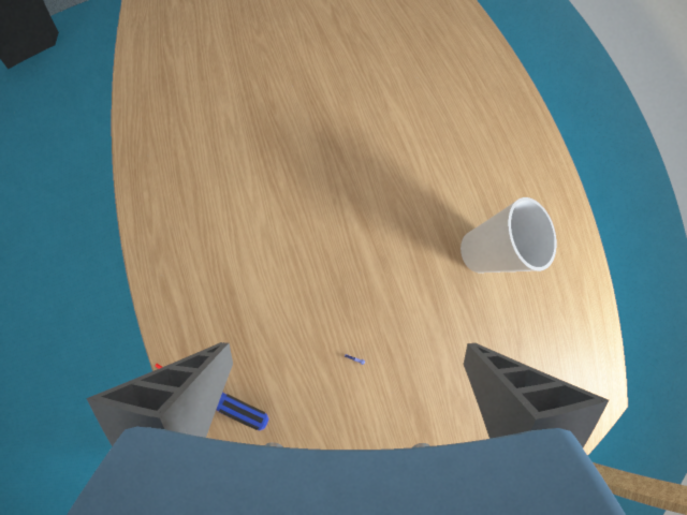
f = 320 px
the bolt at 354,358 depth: 0.272 m
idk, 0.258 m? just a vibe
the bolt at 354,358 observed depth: 0.272 m
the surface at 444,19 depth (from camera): 0.407 m
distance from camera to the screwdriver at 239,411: 0.226 m
